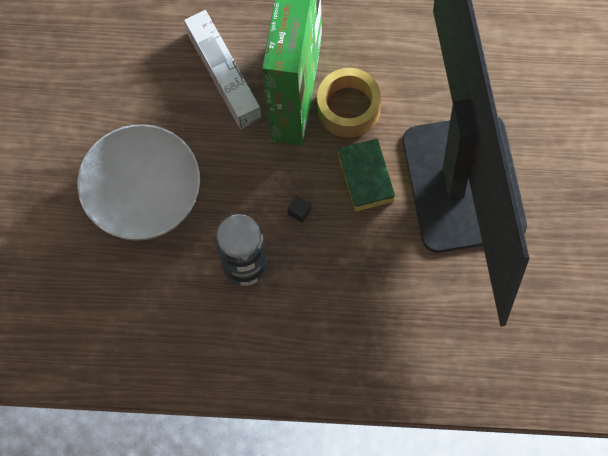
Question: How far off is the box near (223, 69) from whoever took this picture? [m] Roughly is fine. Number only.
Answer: 2.5

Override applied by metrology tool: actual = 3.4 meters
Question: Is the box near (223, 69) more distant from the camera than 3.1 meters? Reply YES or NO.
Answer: YES

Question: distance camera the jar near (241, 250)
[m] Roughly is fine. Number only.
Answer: 3.1

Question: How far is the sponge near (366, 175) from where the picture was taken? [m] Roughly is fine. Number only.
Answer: 3.3

